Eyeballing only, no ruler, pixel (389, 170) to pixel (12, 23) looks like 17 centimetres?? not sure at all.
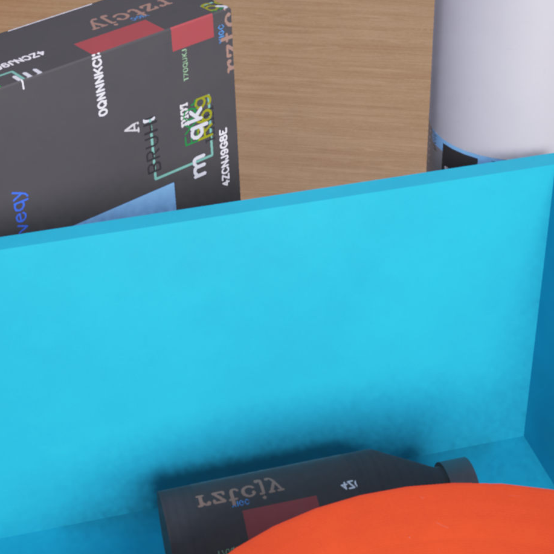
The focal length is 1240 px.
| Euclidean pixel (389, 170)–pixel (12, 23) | 108 centimetres |
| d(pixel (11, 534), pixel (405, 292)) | 23 centimetres |
